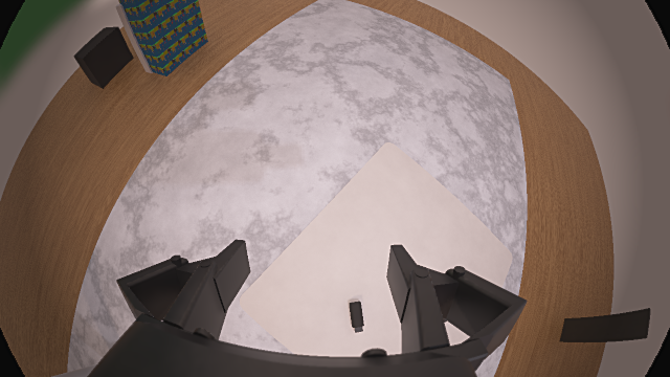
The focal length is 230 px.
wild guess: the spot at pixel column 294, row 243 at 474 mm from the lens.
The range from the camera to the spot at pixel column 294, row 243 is 352 mm.
